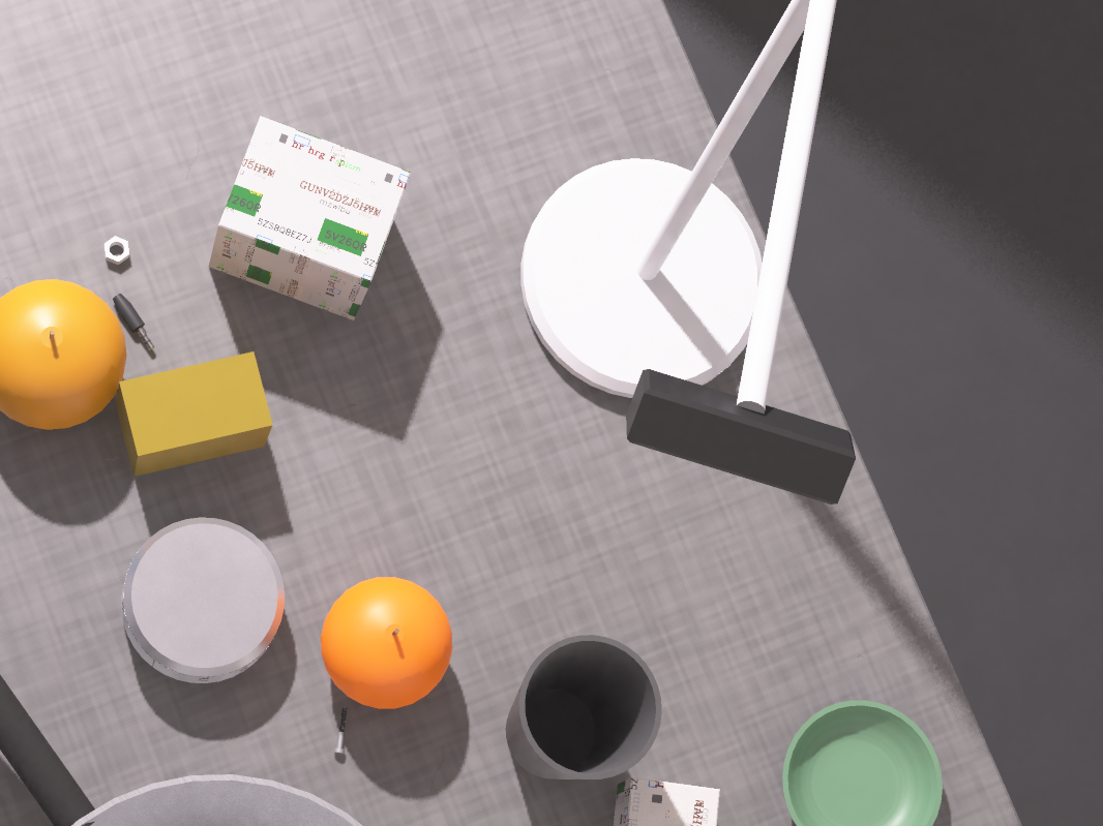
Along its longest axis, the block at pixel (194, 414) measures 8 centimeters.
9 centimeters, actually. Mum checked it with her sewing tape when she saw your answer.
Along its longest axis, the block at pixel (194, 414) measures 9 centimeters.
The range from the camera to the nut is 186 centimeters.
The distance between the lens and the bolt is 181 centimeters.
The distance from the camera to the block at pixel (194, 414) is 178 centimeters.
